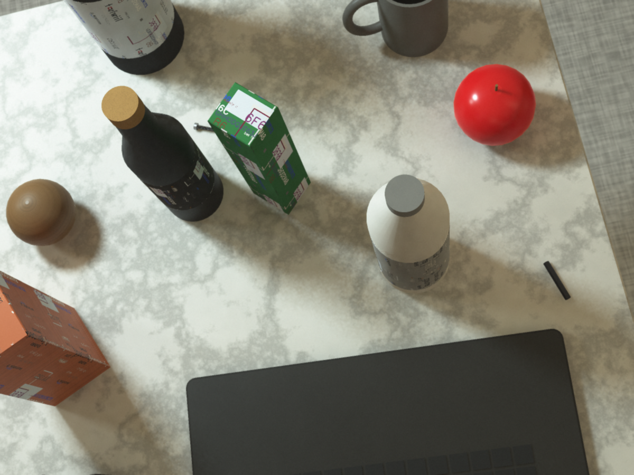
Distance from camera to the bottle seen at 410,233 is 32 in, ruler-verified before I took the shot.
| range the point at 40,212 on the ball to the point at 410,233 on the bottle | 15.9 in |
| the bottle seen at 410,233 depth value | 32 in |
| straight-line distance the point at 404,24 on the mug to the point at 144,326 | 16.4 in |
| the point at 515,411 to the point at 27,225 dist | 20.7 in |
